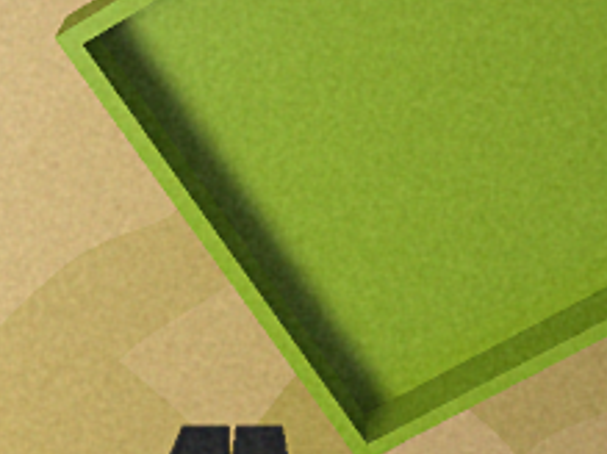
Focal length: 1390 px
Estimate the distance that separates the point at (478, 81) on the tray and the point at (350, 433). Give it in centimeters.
About 11.5 cm.
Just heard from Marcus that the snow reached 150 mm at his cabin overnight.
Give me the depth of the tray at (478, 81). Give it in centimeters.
39.9 cm or so.
